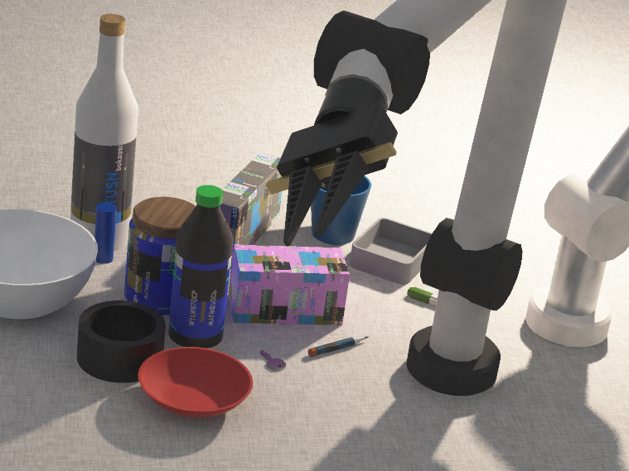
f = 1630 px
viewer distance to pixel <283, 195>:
2.26 m
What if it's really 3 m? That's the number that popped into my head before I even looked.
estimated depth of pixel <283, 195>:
2.26 m
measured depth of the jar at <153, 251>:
1.9 m
